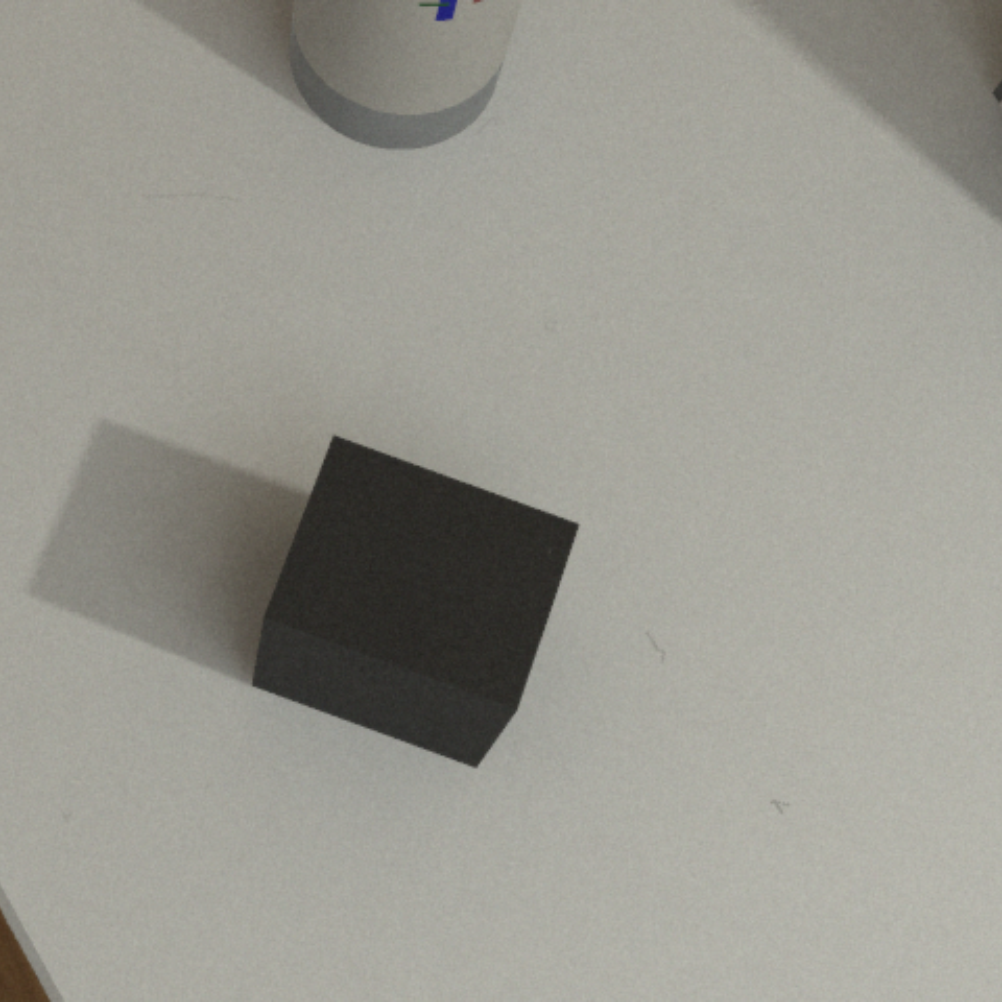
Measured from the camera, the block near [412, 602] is 36 cm away.
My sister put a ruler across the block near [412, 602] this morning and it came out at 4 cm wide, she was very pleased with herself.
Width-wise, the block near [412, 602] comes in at 4 cm.
